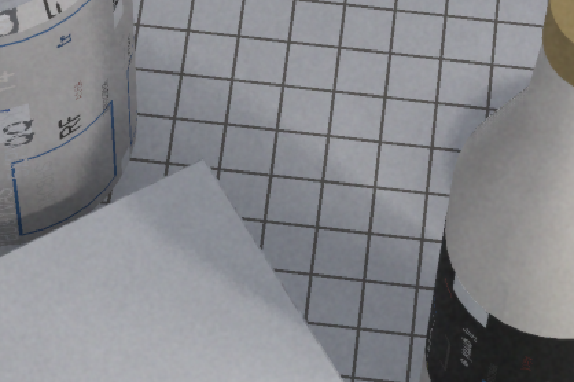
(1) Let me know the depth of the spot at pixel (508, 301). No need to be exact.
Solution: 0.72 meters
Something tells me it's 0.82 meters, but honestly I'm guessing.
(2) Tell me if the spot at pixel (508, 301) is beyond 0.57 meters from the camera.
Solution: yes
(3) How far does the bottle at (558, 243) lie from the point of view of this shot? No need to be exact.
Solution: 0.7 meters
